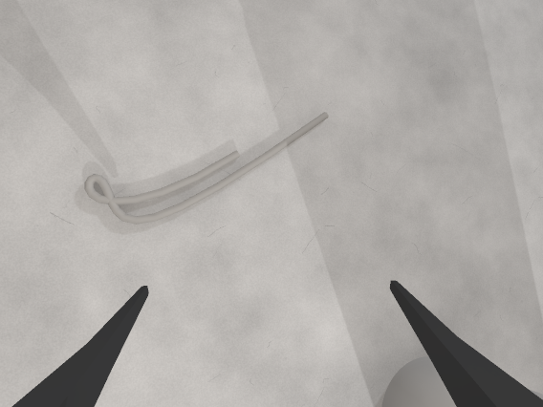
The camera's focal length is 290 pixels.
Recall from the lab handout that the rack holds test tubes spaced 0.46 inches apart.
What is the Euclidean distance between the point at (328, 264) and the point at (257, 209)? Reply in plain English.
About 2 inches apart.

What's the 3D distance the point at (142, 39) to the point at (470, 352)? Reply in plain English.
Looks like 7.6 inches.

